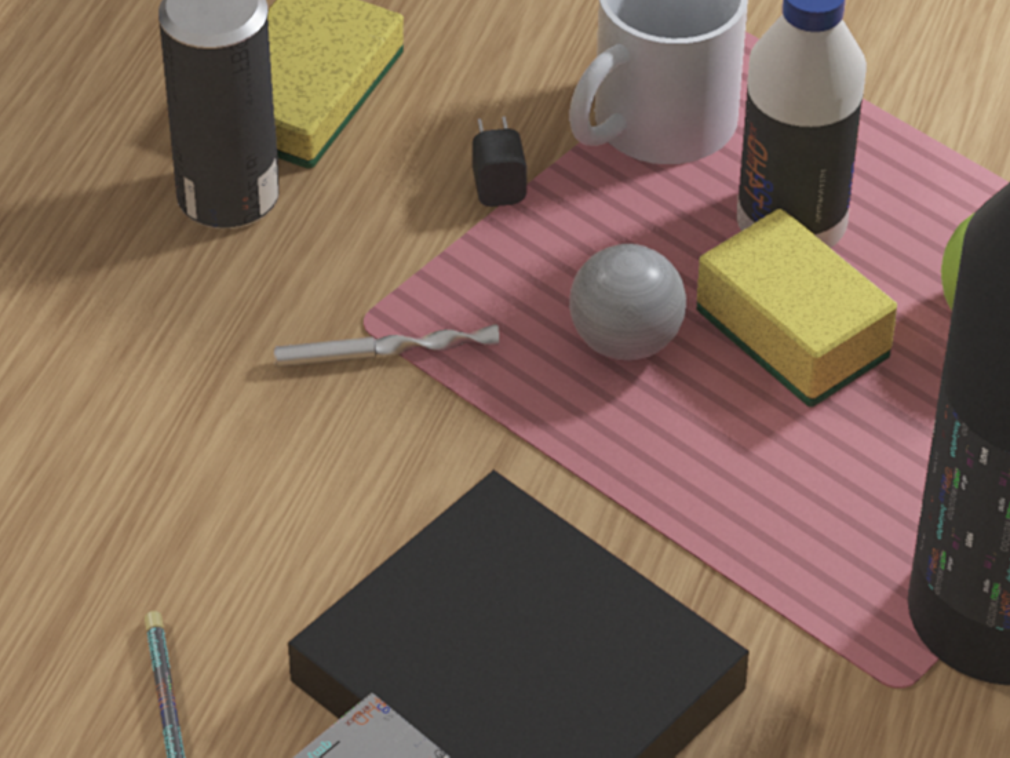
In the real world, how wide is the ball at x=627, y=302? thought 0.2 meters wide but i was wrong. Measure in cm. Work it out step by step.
Depth ≈ 148.8 cm
Endpoints: (587, 261), (668, 342)
Size in the image = √((668 − 587)² + (342 − 261)²) = 115 px
Focal length ≈ 3090 px
True size = depth × size in the image ÷ focal length = 148.8 × 115 ÷ 3090 = 5.5 cm
